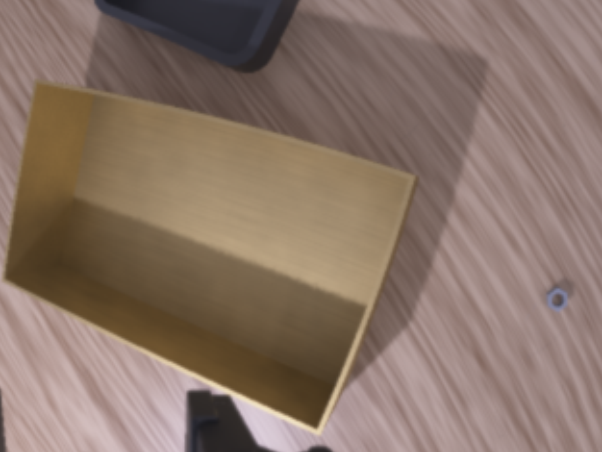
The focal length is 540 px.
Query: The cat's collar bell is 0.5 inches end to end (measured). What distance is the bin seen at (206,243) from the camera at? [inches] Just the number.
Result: 14.7
